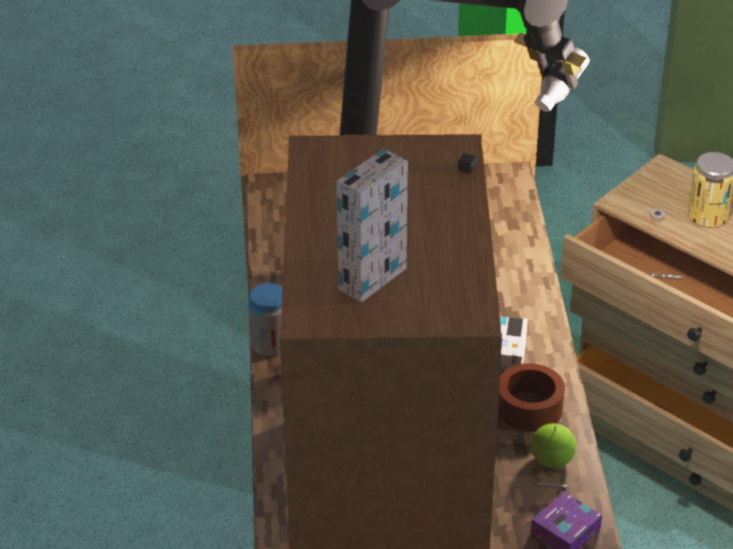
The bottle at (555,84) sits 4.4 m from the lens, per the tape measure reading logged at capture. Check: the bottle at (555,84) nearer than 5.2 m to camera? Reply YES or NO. YES.
